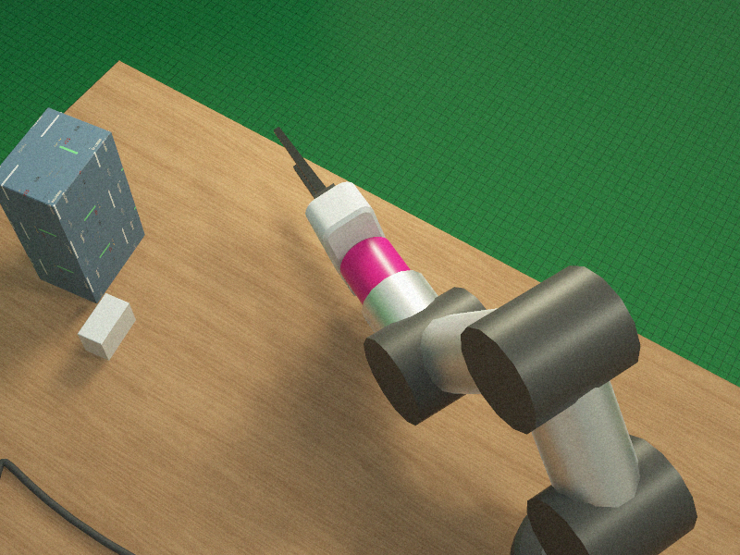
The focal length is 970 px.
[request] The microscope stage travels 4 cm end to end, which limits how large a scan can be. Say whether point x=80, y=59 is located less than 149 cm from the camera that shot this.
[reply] Nope
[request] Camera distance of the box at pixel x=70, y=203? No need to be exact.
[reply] 84 cm from the camera.
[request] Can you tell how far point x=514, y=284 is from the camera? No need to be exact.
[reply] Roughly 98 cm from the viewpoint.
